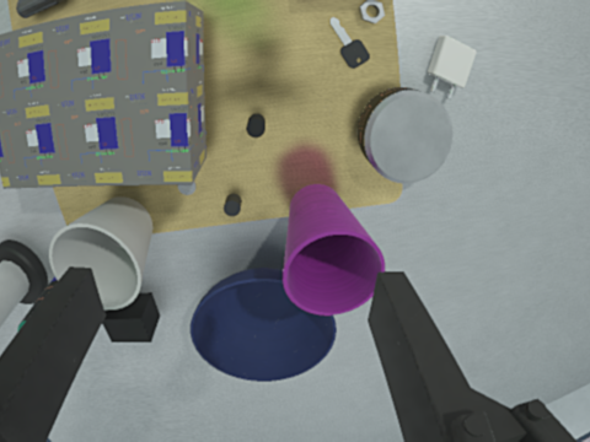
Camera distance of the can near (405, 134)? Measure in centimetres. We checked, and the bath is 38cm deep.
29.3 cm
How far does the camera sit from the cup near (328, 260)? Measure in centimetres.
32.3 cm
